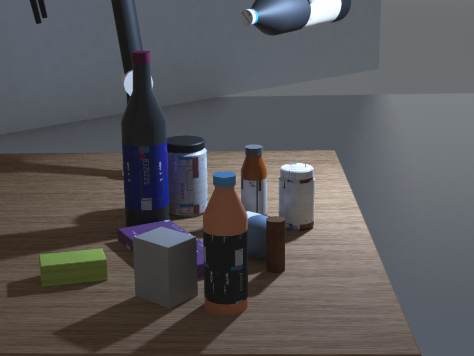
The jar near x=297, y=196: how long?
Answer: 0.113 metres
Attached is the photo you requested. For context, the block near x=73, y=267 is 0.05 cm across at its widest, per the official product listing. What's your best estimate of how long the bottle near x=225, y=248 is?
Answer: 0.191 metres
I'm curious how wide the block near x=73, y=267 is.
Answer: I think there's been a mix-up: it looks like 0.05 metres, not 0.05 cm.
